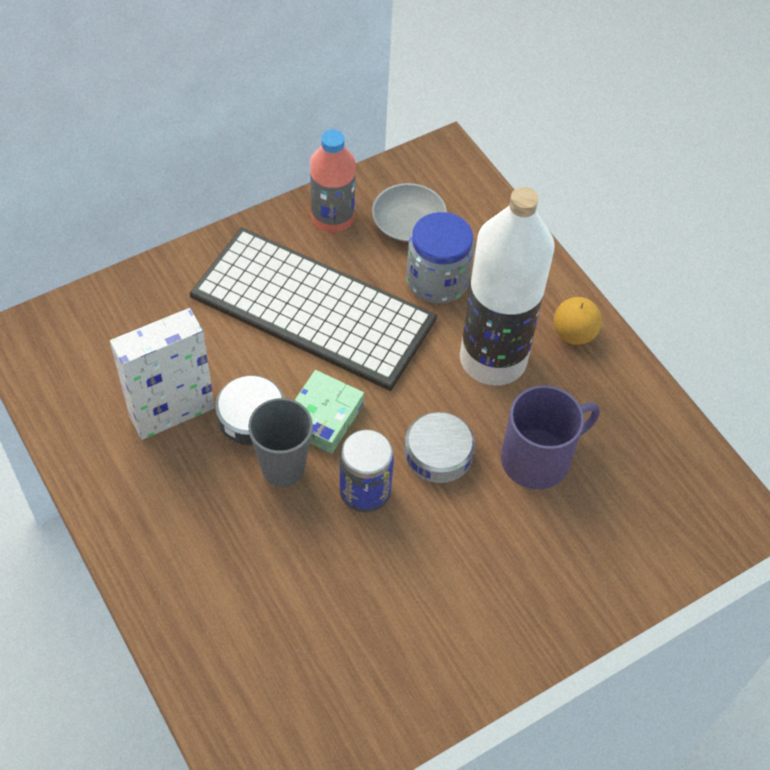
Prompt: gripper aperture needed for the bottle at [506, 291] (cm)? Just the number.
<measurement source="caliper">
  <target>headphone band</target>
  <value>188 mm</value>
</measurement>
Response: 9

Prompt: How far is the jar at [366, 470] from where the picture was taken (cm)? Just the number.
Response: 141

